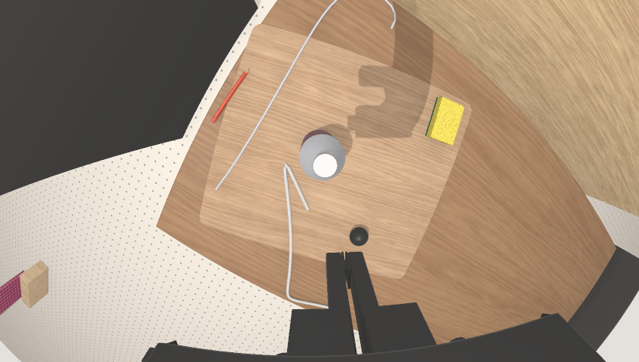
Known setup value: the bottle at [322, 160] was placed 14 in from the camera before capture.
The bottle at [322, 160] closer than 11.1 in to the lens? no
